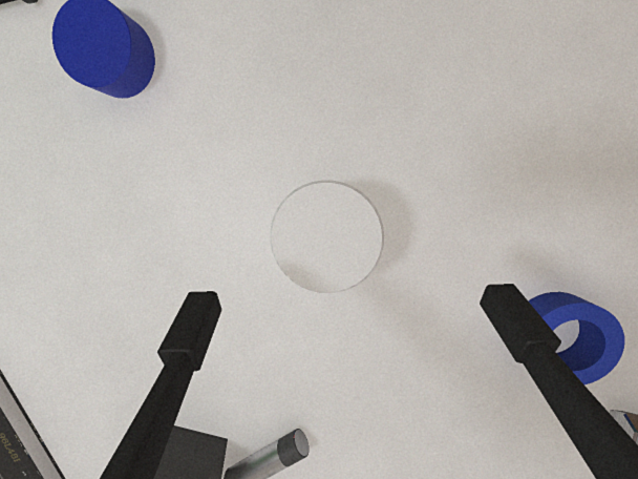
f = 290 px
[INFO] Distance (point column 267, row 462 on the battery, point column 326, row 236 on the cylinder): 17.1 centimetres
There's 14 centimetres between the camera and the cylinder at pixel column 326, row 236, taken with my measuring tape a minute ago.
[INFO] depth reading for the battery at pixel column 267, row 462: 19.7 centimetres
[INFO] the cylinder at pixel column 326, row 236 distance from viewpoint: 14 centimetres
